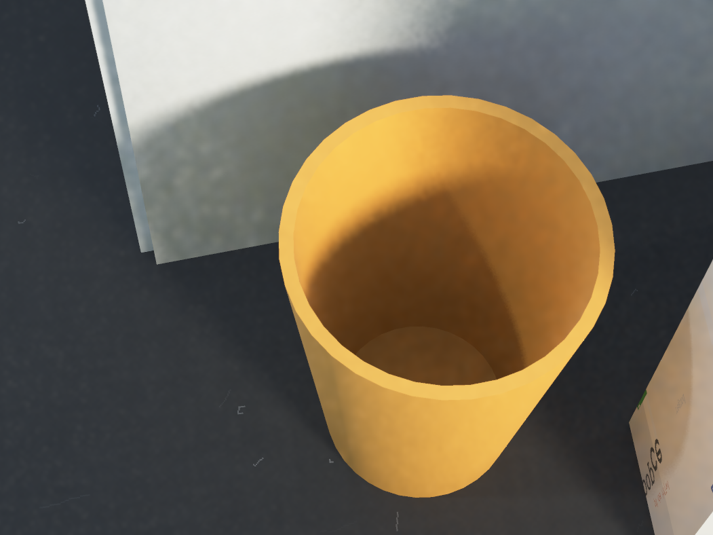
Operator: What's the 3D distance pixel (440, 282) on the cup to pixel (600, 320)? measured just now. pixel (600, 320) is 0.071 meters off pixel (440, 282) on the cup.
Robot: 0.071 meters
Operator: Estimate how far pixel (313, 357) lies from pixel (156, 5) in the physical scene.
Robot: 0.109 meters
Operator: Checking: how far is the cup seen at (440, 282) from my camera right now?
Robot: 0.573 meters
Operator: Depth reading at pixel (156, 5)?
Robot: 0.465 meters
